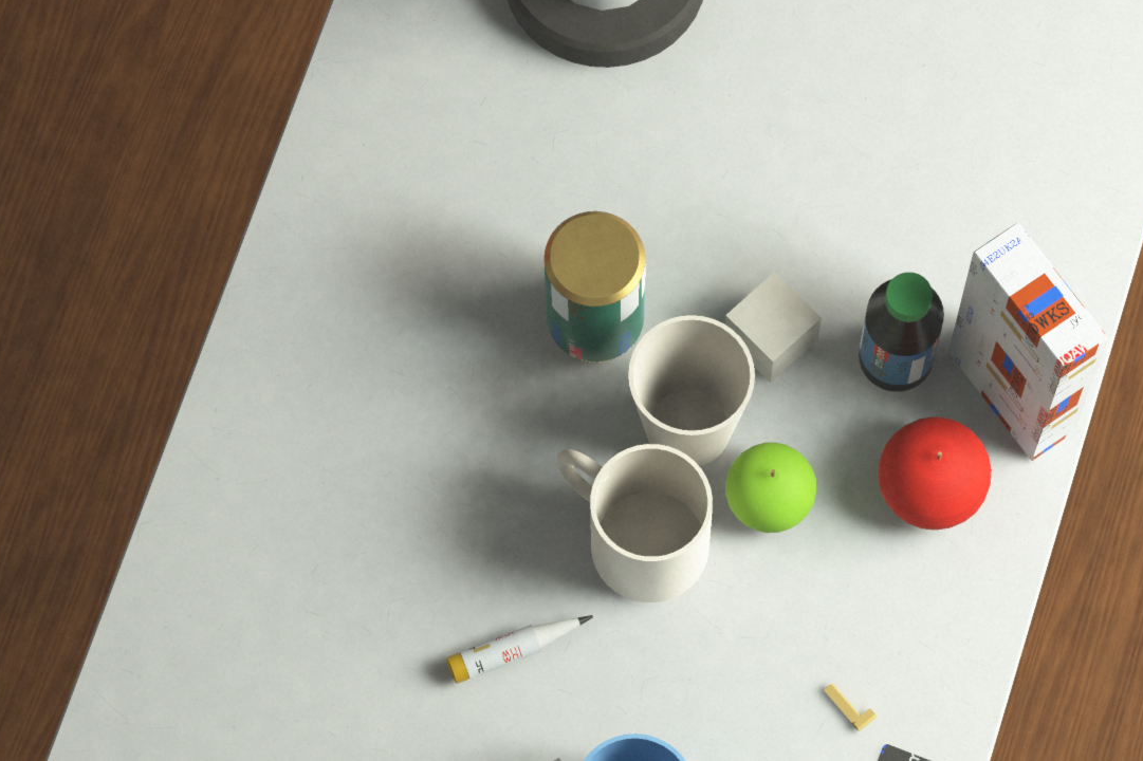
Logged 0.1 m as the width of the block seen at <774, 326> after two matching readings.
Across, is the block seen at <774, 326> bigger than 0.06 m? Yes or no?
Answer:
Yes.
